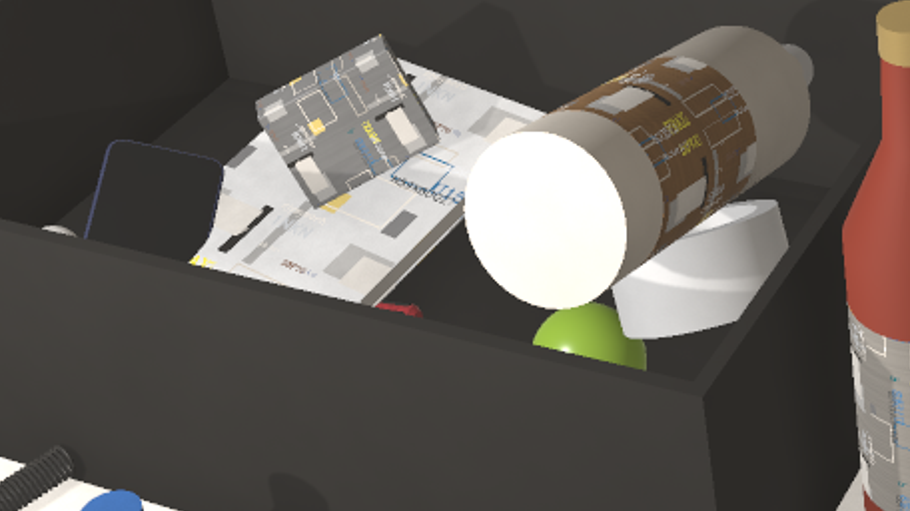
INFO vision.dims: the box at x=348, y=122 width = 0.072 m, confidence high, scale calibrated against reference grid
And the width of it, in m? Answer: 0.072 m
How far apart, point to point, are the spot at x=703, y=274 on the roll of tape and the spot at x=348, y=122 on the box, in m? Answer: 0.24 m
